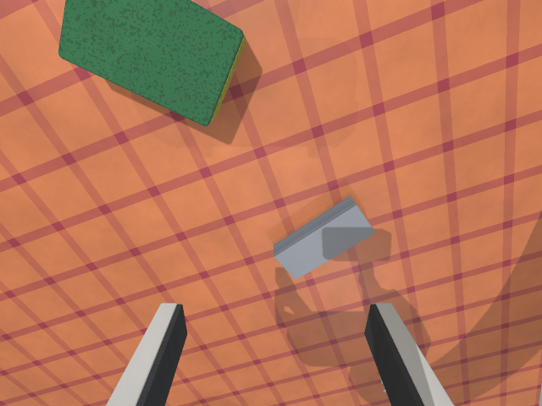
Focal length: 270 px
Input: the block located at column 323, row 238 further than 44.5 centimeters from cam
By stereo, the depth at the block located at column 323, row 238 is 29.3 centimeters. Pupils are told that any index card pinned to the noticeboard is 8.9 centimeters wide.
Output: nope
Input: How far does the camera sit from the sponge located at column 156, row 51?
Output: 19.8 centimeters
